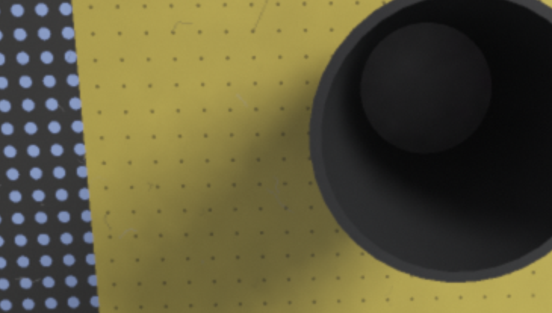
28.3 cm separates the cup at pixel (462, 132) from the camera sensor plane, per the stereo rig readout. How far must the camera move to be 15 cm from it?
13.3 cm
